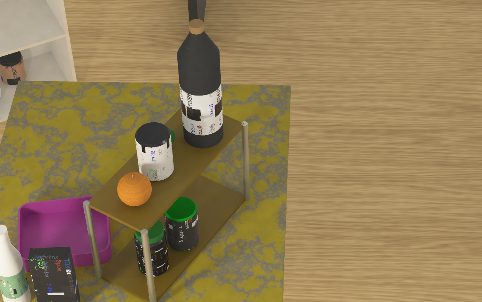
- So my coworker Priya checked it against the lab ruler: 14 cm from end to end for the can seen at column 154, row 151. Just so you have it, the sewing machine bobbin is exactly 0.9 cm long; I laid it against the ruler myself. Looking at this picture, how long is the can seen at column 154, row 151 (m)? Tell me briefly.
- From what you told me, 0.14 m.
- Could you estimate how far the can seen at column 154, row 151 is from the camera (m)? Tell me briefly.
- Depth: 2.67 m.
